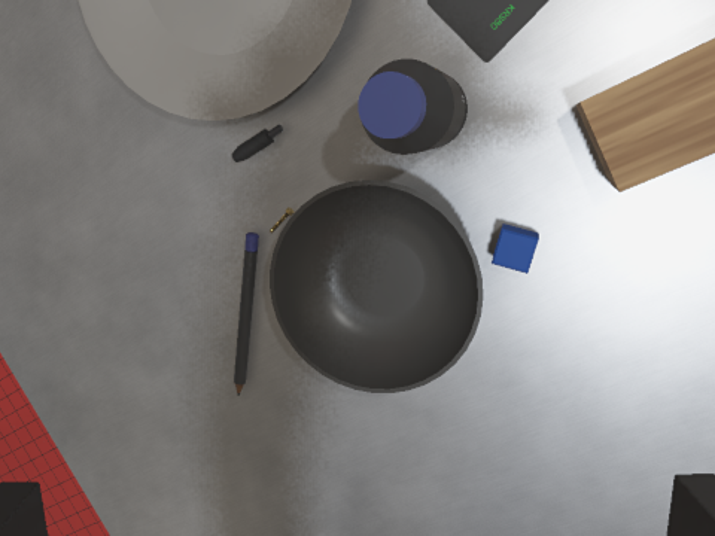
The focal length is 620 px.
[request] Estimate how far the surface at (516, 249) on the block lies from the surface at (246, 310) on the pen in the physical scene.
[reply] 19.6 cm
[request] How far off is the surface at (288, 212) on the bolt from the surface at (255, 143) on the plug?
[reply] 5.1 cm
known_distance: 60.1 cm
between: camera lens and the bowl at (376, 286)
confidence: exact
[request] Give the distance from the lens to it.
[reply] 60.1 cm
